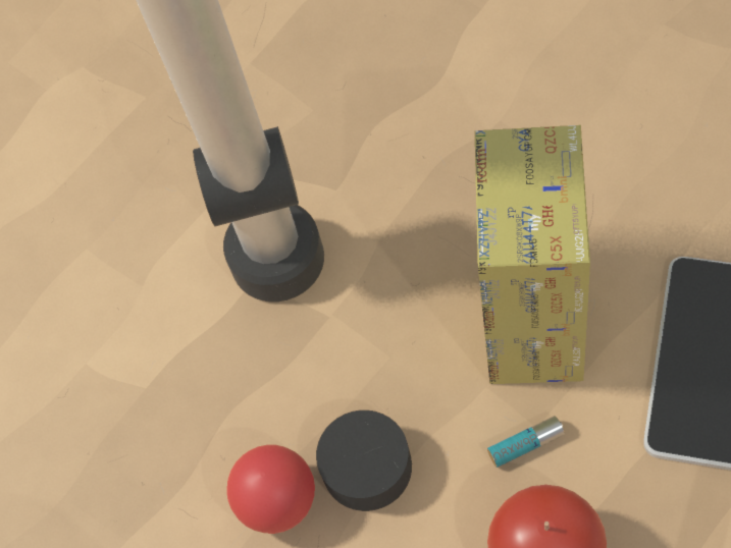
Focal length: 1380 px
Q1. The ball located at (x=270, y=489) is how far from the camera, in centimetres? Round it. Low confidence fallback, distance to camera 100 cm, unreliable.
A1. 86 cm.

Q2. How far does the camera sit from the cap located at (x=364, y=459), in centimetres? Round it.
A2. Depth: 89 cm.

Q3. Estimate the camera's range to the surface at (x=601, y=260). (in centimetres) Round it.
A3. Estimated at 97 cm.

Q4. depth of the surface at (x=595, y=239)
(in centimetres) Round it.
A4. 98 cm from the camera.

